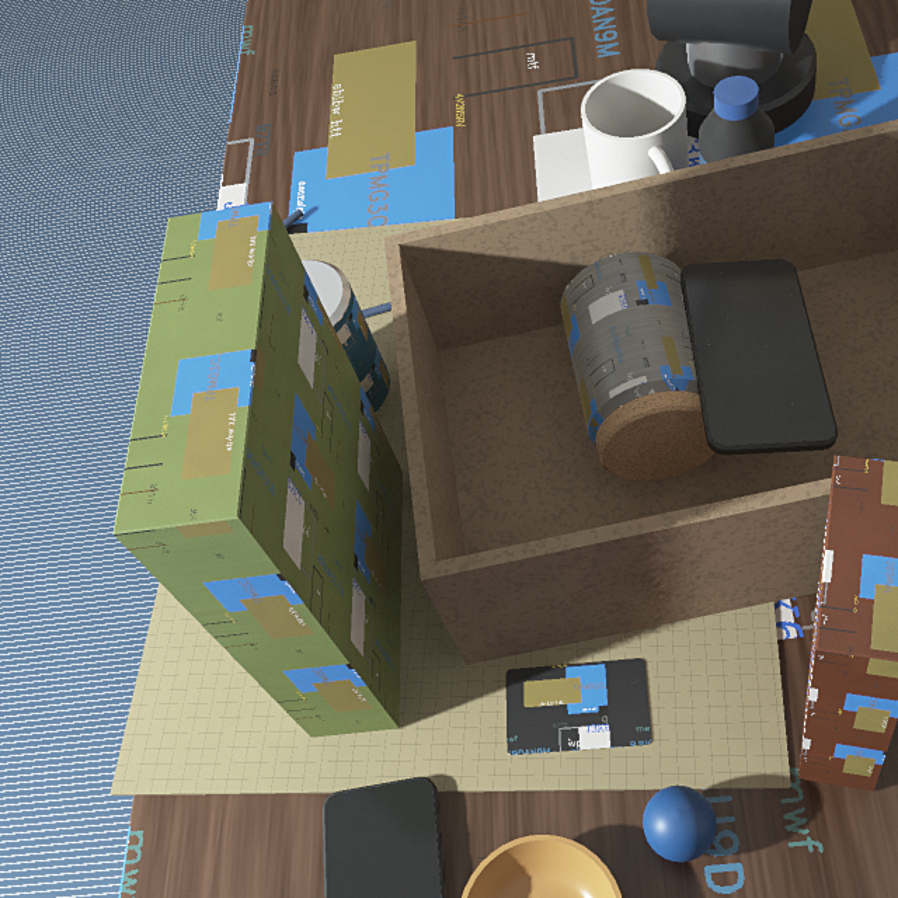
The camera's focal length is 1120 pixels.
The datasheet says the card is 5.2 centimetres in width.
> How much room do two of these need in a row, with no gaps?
It works out to 10.4 centimetres.
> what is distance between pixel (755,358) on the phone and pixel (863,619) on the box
Straight line: 24.9 centimetres.
